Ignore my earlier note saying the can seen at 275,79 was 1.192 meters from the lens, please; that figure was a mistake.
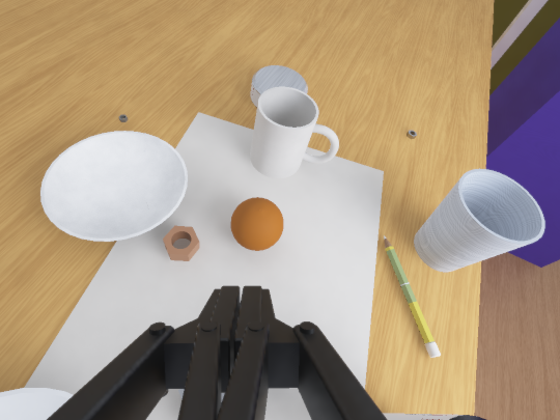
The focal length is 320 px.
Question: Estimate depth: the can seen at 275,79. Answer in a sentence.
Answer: That's 0.467 meters.

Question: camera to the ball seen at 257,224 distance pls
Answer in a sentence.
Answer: It's 0.314 meters away.

